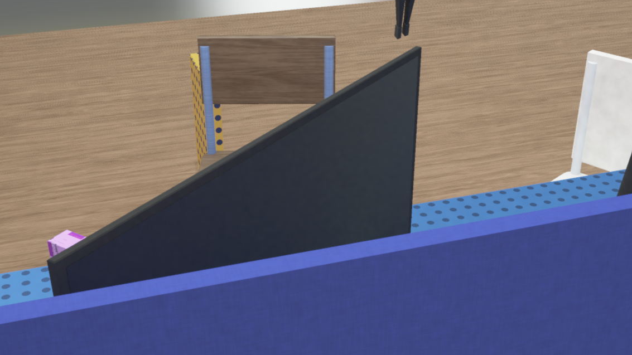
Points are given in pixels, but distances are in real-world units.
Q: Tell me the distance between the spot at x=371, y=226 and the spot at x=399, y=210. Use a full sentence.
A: In the real scene, the spot at x=371, y=226 and the spot at x=399, y=210 are separated by 7.6cm, point to point.
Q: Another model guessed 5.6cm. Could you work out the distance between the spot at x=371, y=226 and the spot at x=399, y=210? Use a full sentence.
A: Between the spot at x=371, y=226 and the spot at x=399, y=210, the distance is 7.6cm.
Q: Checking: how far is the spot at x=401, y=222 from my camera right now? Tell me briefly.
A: The spot at x=401, y=222 is at a depth of 109.2cm.
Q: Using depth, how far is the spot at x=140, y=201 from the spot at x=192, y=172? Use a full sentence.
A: From the spot at x=140, y=201 to the spot at x=192, y=172 it is 31.5cm.
